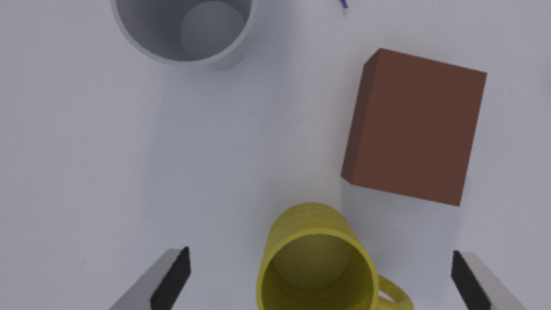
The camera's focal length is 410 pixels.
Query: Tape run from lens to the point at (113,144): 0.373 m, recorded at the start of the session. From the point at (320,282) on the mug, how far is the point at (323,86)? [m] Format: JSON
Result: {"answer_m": 0.173}
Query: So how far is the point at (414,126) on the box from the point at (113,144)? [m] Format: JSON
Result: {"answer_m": 0.253}
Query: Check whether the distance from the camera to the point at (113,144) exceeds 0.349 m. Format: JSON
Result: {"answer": true}
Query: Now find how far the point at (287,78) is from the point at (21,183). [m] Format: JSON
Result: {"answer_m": 0.242}
